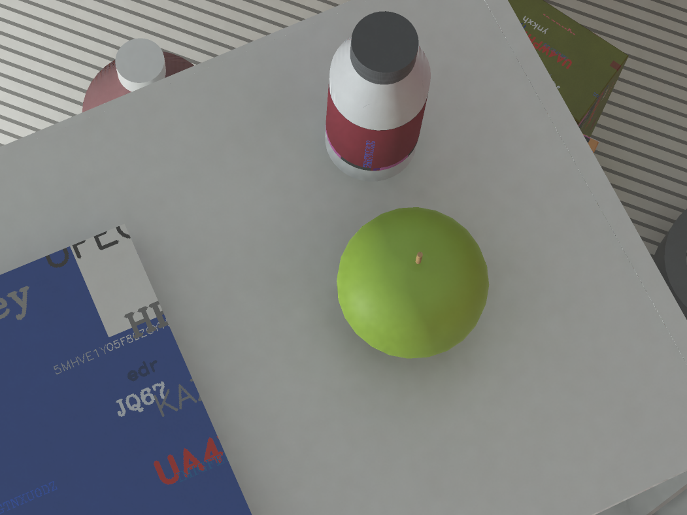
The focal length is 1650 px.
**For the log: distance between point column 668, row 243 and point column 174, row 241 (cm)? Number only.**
55.4

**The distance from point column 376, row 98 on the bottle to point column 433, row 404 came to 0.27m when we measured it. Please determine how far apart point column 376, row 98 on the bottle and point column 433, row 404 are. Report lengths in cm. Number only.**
27

